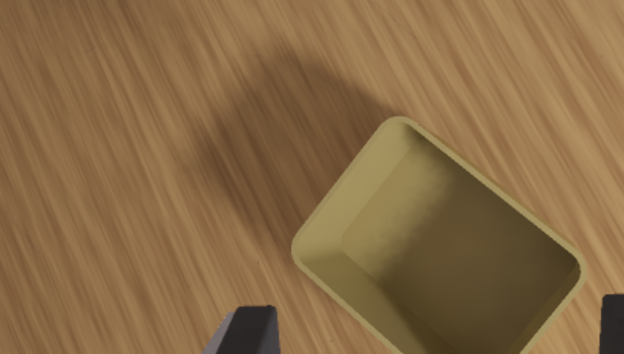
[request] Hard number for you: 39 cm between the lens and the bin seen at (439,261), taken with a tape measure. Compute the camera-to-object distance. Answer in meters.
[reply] 0.39 m
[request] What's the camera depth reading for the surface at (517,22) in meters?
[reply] approximately 0.383 m
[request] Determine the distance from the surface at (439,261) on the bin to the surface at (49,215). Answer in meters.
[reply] approximately 0.274 m
